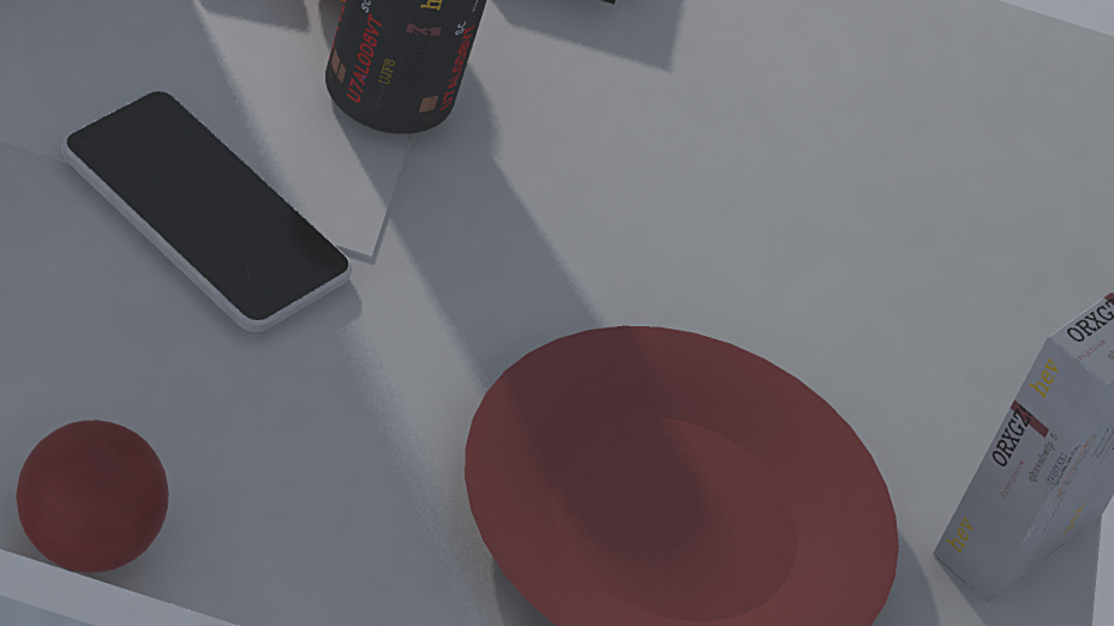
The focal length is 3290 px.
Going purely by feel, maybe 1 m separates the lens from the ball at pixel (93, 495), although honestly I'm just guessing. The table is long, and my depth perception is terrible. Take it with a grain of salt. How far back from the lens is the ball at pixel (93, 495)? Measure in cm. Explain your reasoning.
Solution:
True span ≈ 6.6 cm
Opposite edges: (31, 542), (153, 450)
Span in the image = √((153 - 31)² + (542 - 450)²) = 153 px
Distance from the camera = focal length · true span / span in the image = 3290 · 6.6 / 153 = 141.9 cm
